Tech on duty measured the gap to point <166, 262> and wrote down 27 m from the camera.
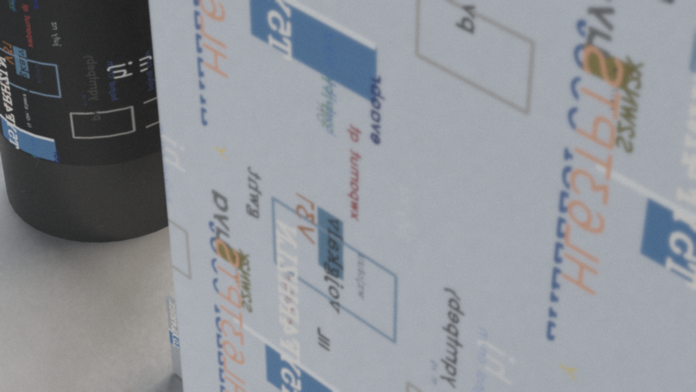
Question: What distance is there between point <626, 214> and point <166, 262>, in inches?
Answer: approximately 15.5 inches

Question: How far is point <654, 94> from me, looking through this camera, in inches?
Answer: approximately 11.6 inches

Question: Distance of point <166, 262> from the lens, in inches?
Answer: Roughly 27 inches. The 27 m figure must have the wrong number or unit.

